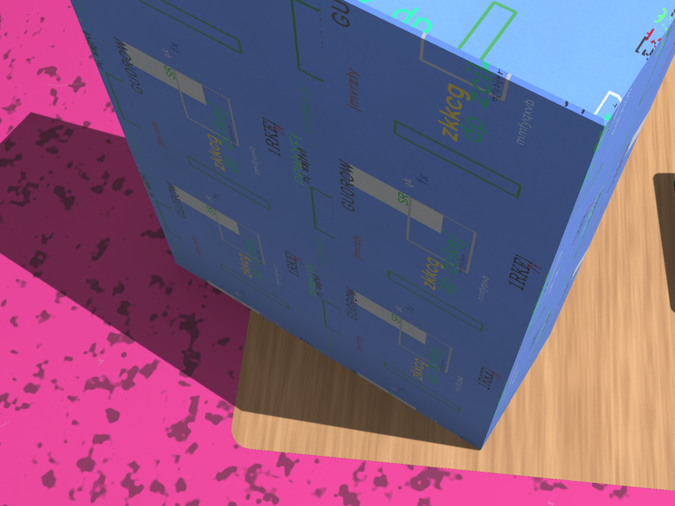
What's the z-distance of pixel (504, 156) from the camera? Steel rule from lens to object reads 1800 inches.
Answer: About 7.5 inches, going by the photo. Is 1800 inches a typo?
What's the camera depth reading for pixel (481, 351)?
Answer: around 10.9 inches
